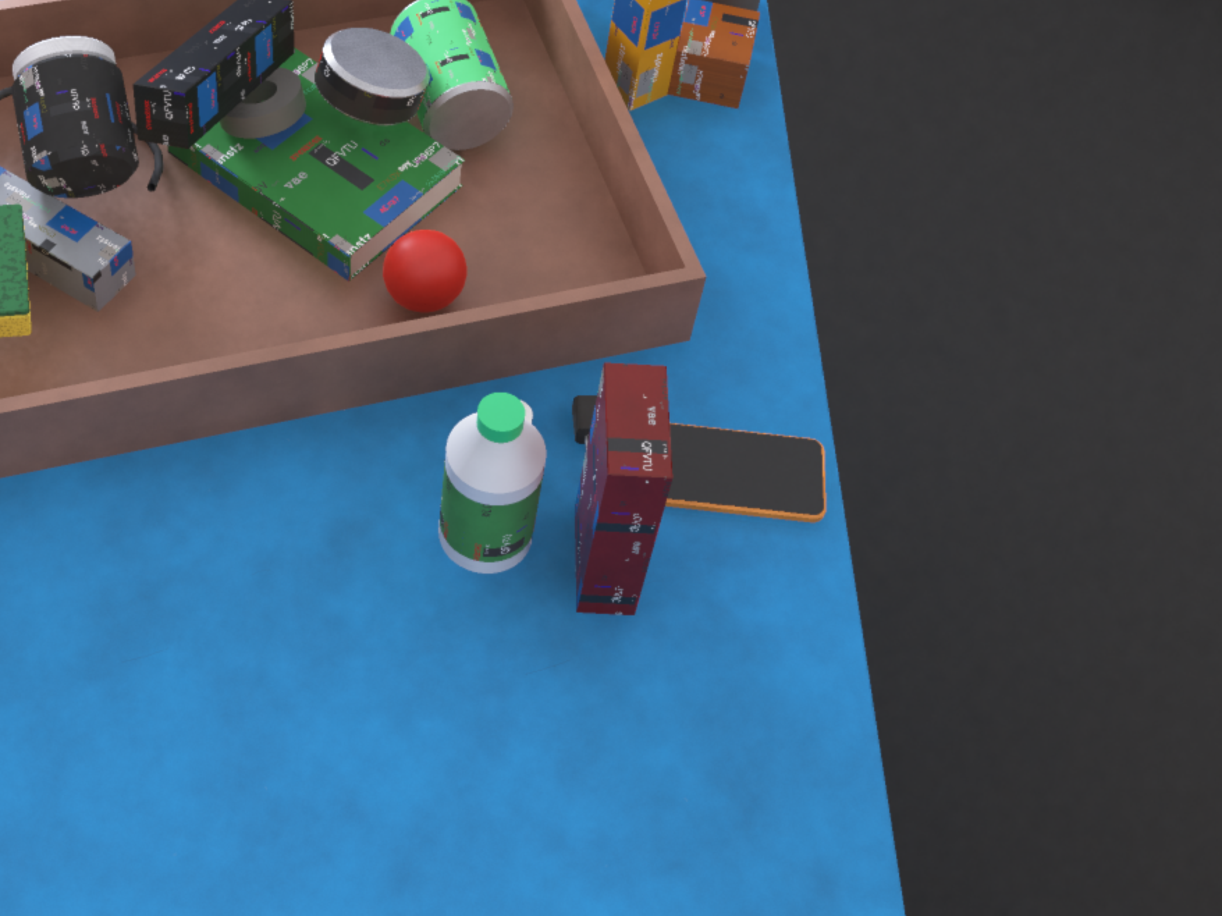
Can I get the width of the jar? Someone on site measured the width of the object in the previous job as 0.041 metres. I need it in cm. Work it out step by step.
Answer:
Depth ≈ 133.6 cm
Endpoints: (18, 126), (128, 107)
Span in the image = √((128 - 18)² + (126 - 107)²) = 112 px
Focal length ≈ 1830 px
True span = depth × span in the image / focal length = 133.6 × 112 / 1830 = 8.2 cm
